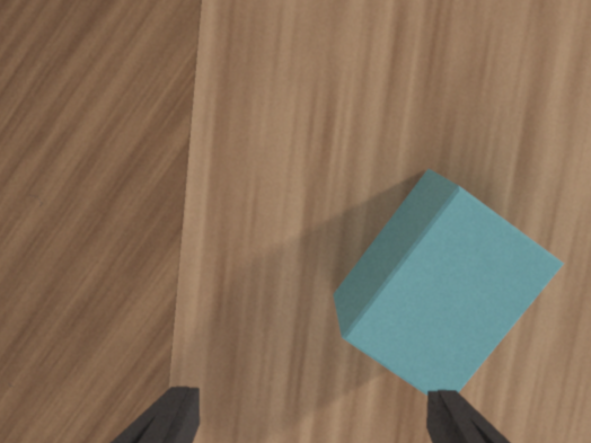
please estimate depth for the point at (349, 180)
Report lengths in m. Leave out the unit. 0.243
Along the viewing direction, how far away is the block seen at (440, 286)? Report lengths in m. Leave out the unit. 0.203
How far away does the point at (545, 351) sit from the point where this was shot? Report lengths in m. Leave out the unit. 0.257
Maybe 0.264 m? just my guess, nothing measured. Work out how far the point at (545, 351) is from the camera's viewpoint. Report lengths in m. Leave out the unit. 0.257
